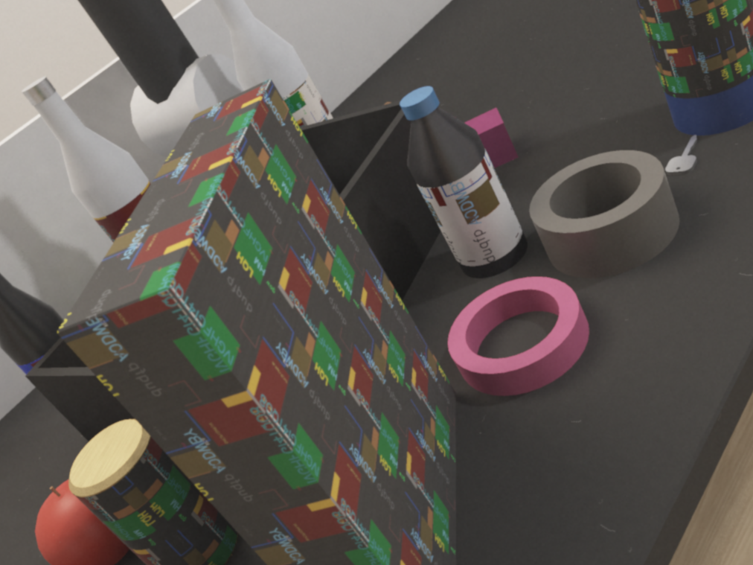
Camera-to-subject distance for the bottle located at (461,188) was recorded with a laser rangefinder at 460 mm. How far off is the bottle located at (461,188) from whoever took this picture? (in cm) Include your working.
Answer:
Distance from the camera = 46.0 cm (given)
So the depth is 46.0 cm.
